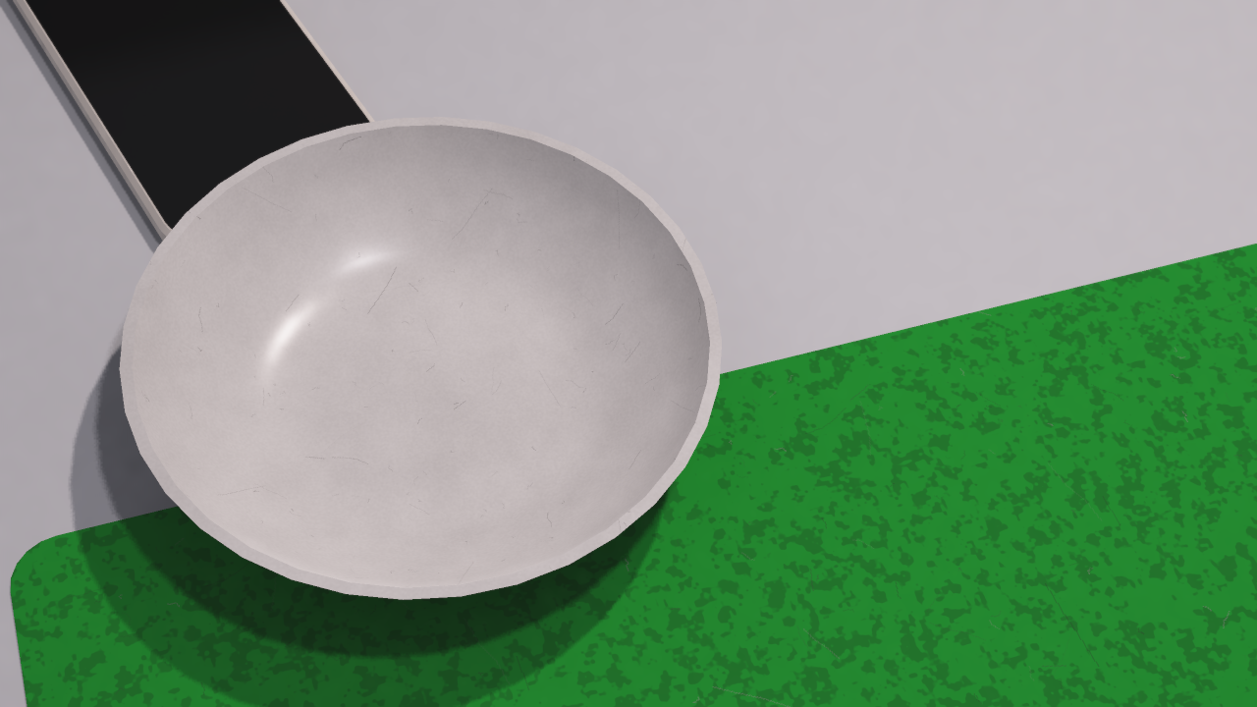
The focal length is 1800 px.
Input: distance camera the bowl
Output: ~47.6 cm.
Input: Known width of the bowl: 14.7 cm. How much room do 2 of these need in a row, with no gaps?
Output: 29.4 cm.
